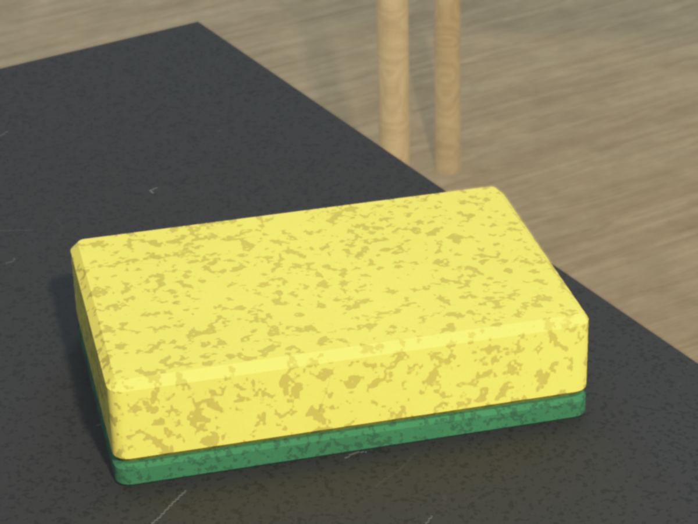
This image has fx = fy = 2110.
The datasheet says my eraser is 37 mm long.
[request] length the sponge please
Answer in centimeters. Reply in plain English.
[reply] The overall length of the sponge works out to 11.7cm.
